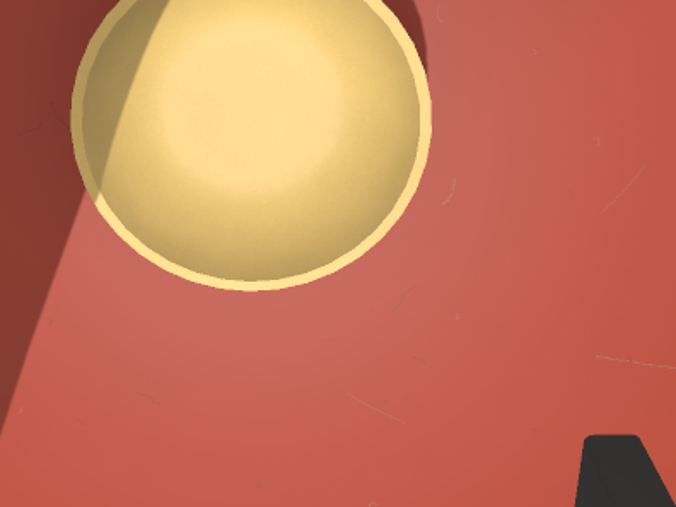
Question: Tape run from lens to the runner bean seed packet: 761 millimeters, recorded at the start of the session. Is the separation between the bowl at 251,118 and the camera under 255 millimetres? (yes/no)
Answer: No

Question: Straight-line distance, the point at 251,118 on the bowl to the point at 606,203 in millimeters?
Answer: I'd say 108 millimetres.

